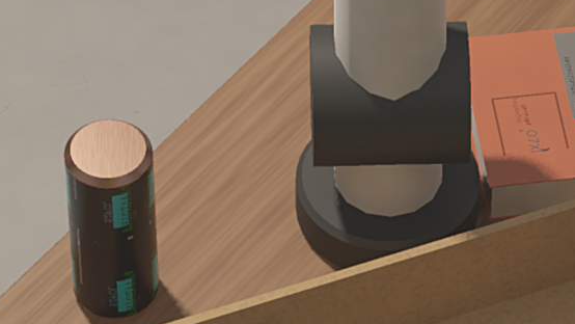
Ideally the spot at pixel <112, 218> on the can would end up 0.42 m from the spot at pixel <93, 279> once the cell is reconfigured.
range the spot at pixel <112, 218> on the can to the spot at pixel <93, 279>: 0.06 m
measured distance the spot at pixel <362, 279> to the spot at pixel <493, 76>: 0.21 m
